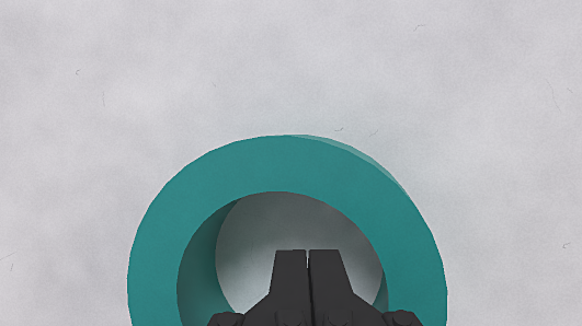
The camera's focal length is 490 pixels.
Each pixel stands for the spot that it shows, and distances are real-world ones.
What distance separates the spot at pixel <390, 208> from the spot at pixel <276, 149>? Taking depth into account, the spot at pixel <390, 208> and the spot at pixel <276, 149> are 0.043 m apart.
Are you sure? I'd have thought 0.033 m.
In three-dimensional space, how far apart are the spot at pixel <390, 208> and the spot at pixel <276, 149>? The spot at pixel <390, 208> and the spot at pixel <276, 149> are 0.043 m apart.
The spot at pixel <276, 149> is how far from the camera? The distance between the lens and the spot at pixel <276, 149> is 0.17 m.
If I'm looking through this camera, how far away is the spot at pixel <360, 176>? The spot at pixel <360, 176> sits 0.167 m from the camera.
